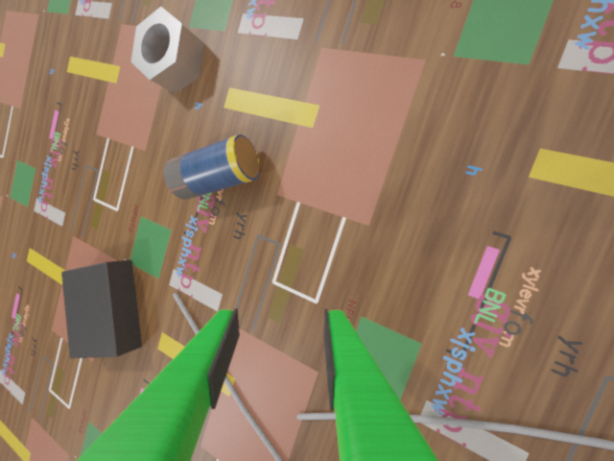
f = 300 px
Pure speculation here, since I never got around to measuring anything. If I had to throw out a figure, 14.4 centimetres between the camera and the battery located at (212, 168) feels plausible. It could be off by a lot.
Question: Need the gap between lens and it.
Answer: roughly 16.3 centimetres

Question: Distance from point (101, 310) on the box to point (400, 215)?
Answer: roughly 20.3 centimetres

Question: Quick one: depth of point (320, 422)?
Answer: roughly 16.4 centimetres

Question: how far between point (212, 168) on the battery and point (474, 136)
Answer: roughly 13.1 centimetres

